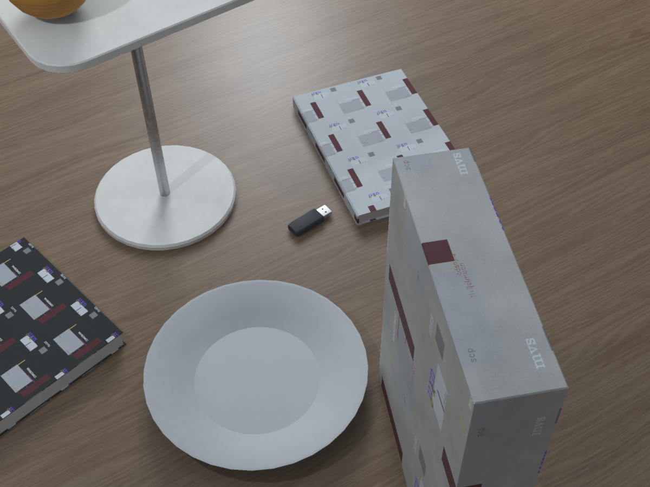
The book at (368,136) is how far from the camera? The camera is 1042 millimetres from the book at (368,136).
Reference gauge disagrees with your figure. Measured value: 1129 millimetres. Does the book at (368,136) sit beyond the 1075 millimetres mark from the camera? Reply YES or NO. YES
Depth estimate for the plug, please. 1053 millimetres.
